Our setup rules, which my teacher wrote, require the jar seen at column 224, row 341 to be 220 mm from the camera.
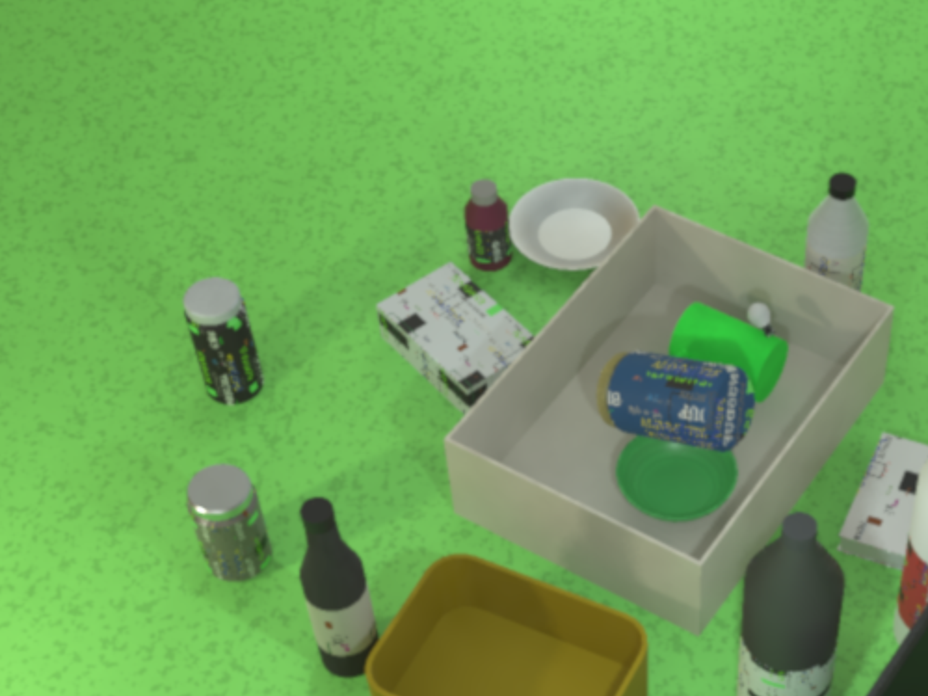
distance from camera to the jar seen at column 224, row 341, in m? around 1.96 metres
